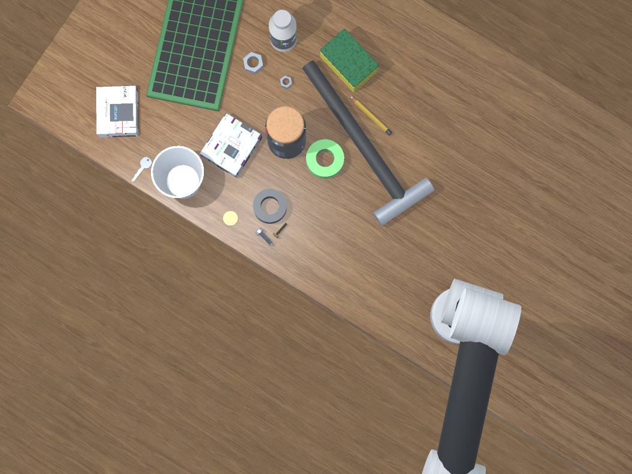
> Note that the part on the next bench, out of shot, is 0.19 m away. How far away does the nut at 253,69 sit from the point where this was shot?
2.04 m
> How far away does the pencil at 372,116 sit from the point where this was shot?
2.03 m
